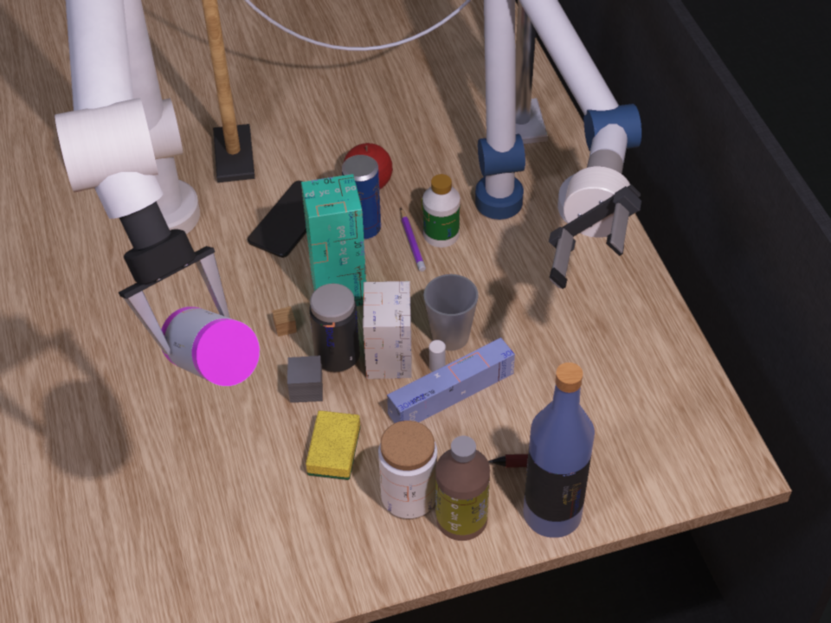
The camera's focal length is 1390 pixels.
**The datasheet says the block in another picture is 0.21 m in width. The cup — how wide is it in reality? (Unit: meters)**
roughly 0.06 m

